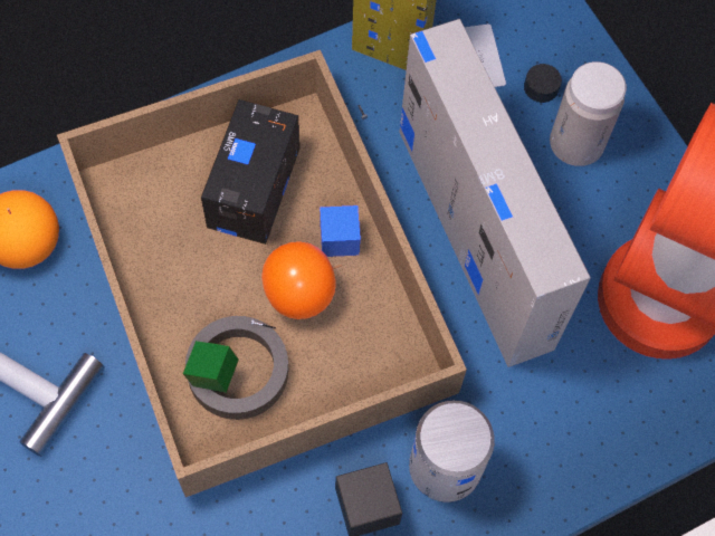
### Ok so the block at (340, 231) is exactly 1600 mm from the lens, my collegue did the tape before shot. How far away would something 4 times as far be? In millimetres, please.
6400

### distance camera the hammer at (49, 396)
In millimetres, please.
1525

